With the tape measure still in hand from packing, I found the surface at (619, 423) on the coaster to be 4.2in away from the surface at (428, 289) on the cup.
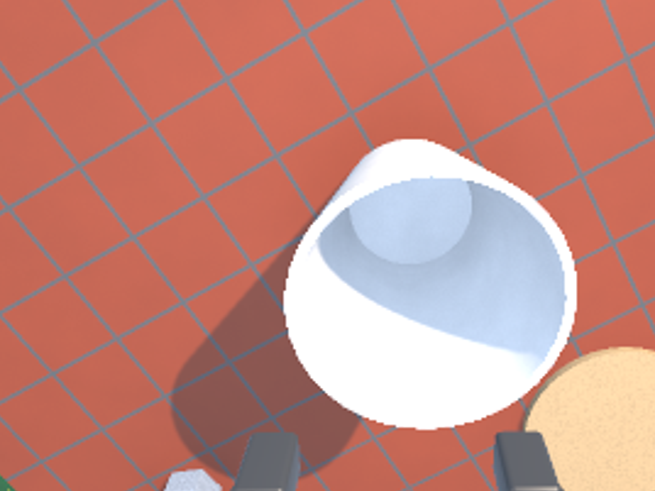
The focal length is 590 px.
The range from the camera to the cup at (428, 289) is 7.5in.
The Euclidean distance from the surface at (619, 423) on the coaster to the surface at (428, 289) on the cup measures 4.2in.
